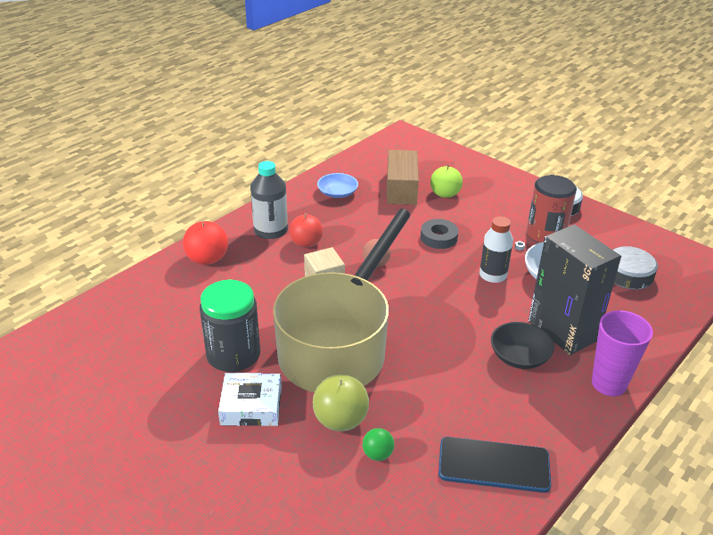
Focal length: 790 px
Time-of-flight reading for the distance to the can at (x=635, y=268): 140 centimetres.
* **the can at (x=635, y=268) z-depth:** 140 centimetres
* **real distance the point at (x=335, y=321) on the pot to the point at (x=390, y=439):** 29 centimetres
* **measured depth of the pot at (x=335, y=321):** 133 centimetres
